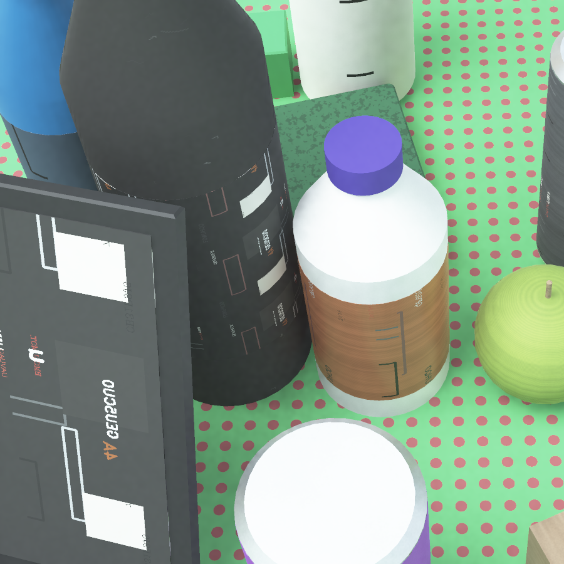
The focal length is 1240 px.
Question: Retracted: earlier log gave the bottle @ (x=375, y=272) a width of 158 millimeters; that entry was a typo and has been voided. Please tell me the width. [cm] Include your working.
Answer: Depth ~ 51.5 cm
Edge pixels: (300, 268), (448, 264)
Size in the image = sqrt((448 - 300)**2 + (268 - 264)**2) = 148 px
Real size = depth * size in the image / focal length = 51.5 * 148 / 1240 = 6.1 cm
